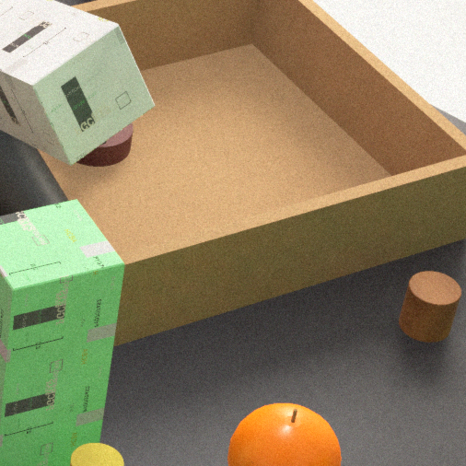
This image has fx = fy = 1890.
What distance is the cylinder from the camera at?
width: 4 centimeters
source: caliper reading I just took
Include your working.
True span = 4.0 cm (as stated)
Edge pixels: (405, 299), (454, 313)
Span in pixels = sqrt((454 - 405)**2 + (313 - 299)**2) = 51 px
Depth = focal length * true span / span in pixels = 1890 * 4.0 / 51 = 148.2 cm
